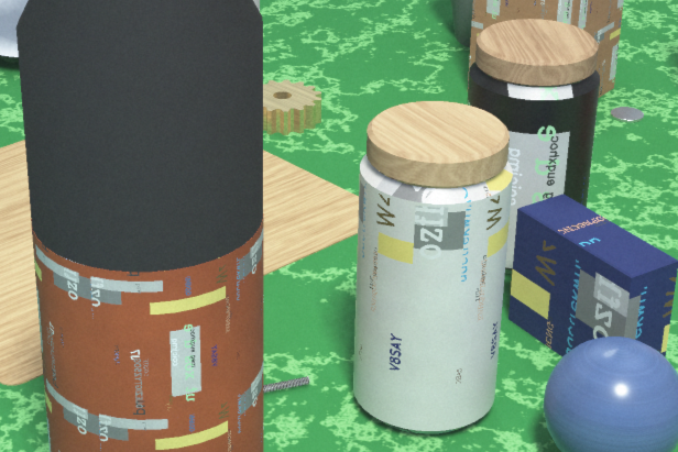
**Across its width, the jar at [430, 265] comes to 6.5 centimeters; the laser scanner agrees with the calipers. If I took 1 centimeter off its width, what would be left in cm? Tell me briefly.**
That would be 5.5 centimeters.

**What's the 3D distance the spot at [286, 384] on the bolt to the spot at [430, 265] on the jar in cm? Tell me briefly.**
Straight line: 11.5 centimeters.

